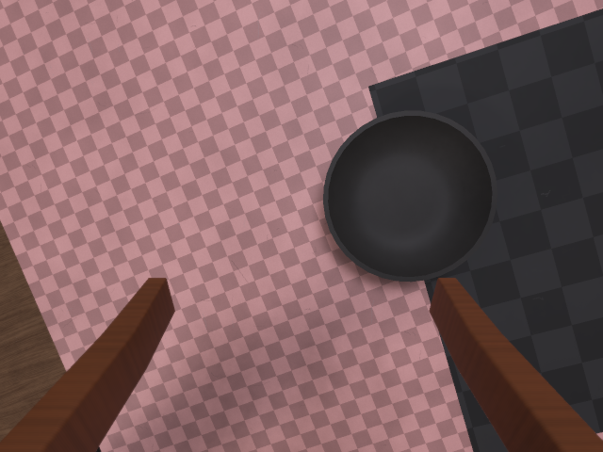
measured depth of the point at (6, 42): 9 inches
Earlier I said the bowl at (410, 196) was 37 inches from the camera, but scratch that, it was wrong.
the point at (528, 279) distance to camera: 8 inches
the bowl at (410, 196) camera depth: 8 inches
